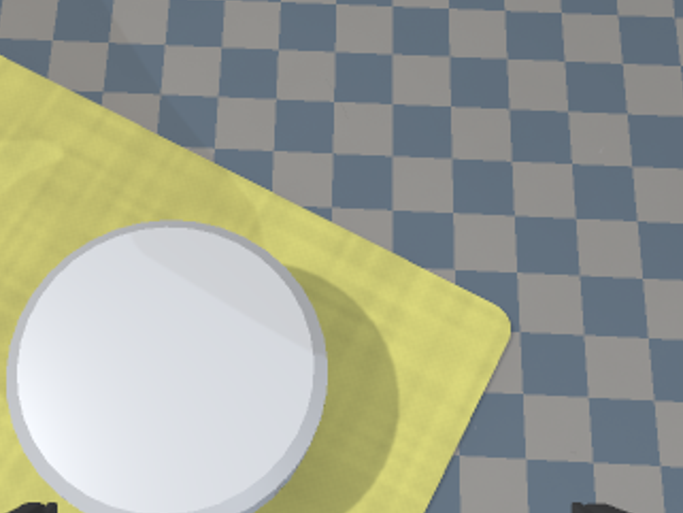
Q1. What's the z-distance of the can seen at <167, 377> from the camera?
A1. 19.5 cm

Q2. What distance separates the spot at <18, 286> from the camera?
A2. 23.6 cm

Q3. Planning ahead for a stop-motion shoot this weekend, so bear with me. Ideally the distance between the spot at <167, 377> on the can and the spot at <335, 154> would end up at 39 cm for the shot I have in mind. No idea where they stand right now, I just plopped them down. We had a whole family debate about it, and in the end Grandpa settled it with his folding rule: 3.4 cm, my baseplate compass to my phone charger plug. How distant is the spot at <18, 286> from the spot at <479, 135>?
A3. 16 cm

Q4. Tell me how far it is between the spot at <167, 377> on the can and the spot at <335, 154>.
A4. 10.6 cm

